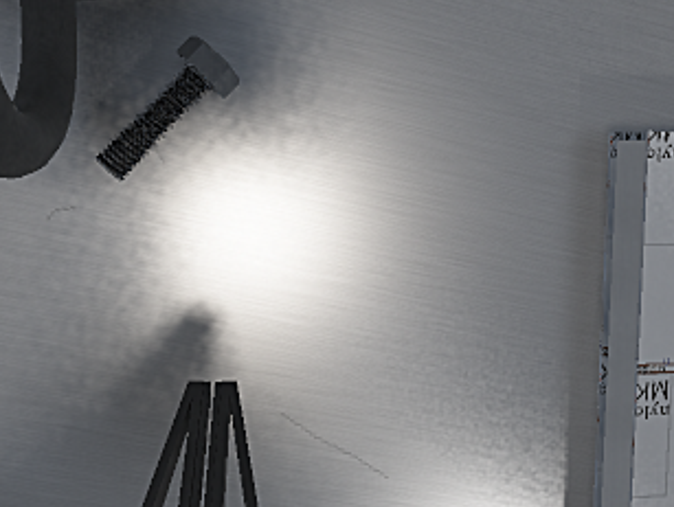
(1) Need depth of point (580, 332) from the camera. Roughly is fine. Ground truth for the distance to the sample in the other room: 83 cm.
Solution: 18 cm
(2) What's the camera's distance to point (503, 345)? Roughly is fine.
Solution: 18 cm
